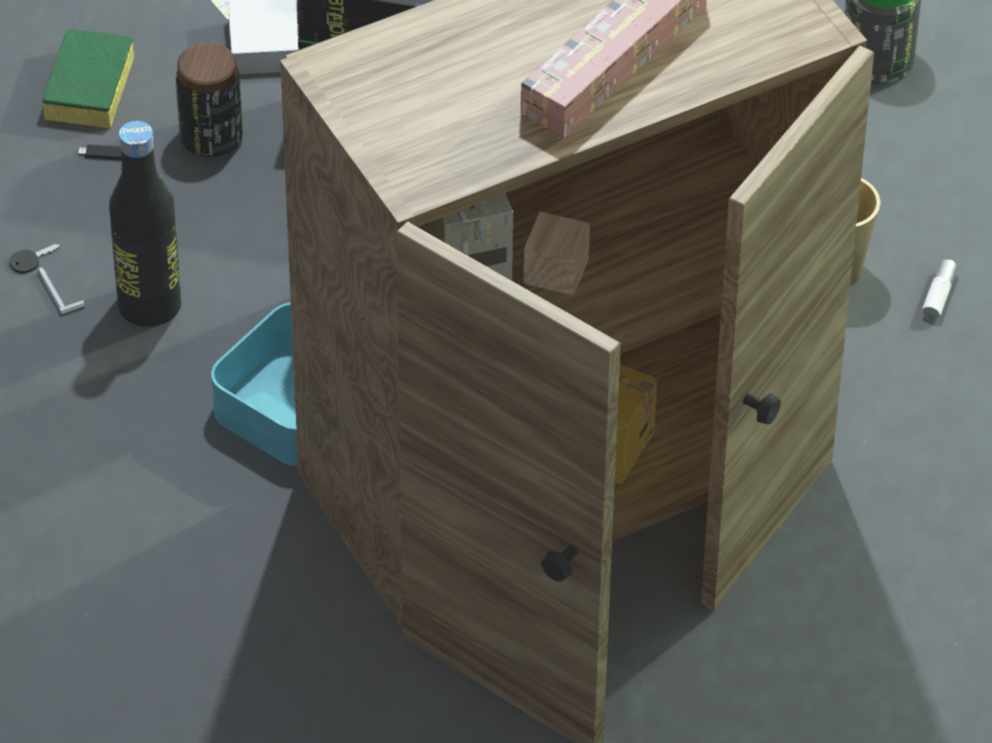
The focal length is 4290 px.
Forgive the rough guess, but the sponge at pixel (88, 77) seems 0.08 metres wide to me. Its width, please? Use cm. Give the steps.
Depth ≈ 422.5 cm
Edges: (53, 66), (122, 89)
Size in the image = √((122 - 53)² + (89 - 66)²) = 73 px
Real size = depth × size in the image / focal length = 422.5 × 73 / 4290 = 7.2 cm
